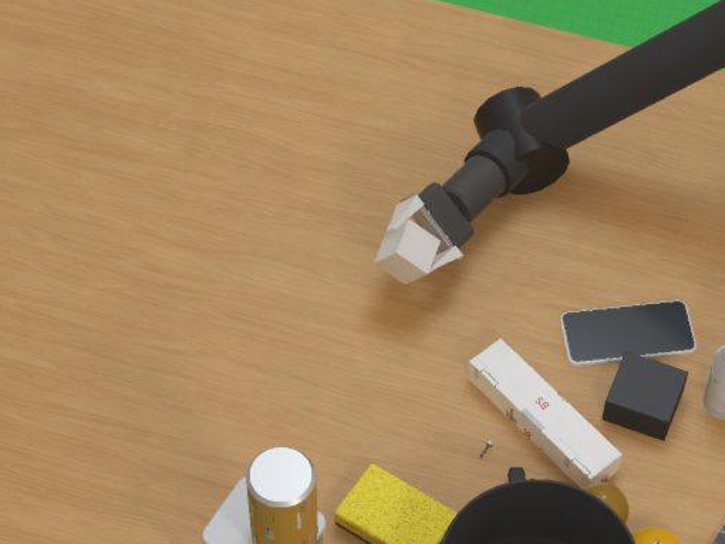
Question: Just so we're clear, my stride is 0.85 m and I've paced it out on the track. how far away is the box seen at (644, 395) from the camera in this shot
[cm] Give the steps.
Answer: True span ~ 7.2 cm
Endpoints: (612, 385), (677, 406)
Span in pixels = sqrt((677 - 612)**2 + (406 - 385)**2) = 68 px
Focal length ~ 2100 px
Distance = focal length * true span / span in pixels = 2100 * 7.2 / 68 = 222.4 cm
